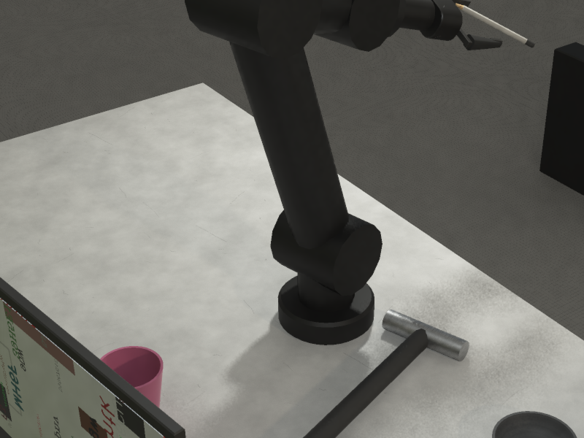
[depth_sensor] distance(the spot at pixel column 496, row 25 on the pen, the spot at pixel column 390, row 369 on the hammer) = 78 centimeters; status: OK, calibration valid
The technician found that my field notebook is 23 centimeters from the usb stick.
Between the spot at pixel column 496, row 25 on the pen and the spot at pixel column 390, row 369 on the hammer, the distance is 78 centimeters.
